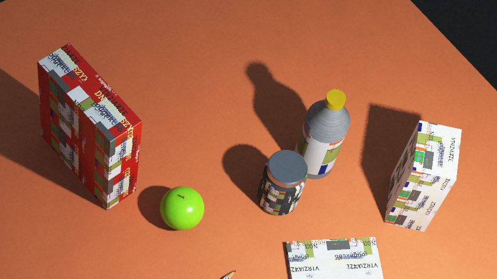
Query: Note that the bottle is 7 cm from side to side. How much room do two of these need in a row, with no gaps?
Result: 14 cm
